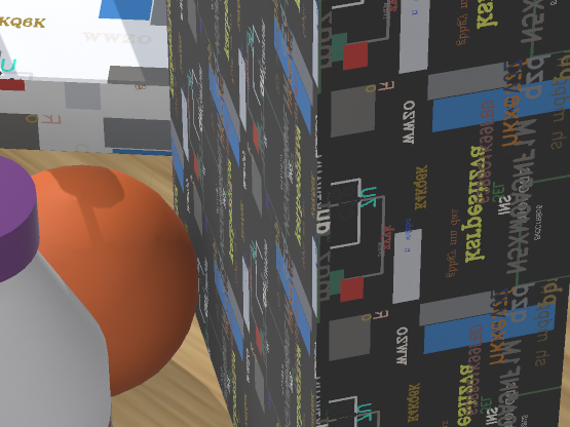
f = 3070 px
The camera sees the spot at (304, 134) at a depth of 67.1 cm.
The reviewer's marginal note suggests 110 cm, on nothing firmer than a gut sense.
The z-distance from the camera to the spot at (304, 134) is 67.1 cm.
